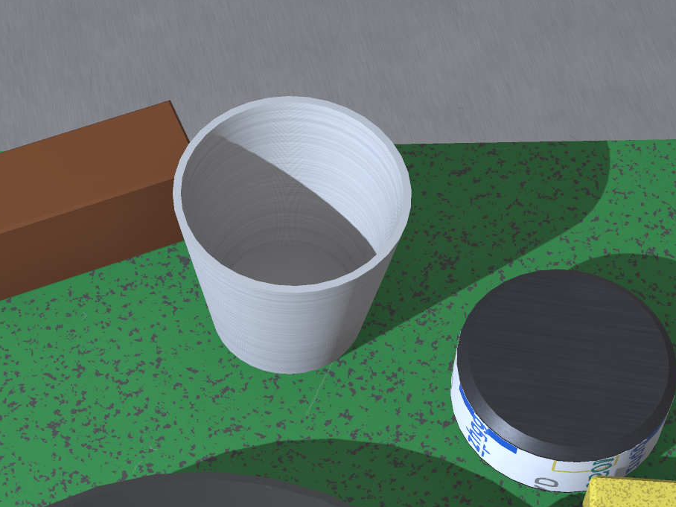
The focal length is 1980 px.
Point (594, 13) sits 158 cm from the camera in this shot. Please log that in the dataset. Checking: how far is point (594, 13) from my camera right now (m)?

The z-distance from the camera to point (594, 13) is 1.58 metres.

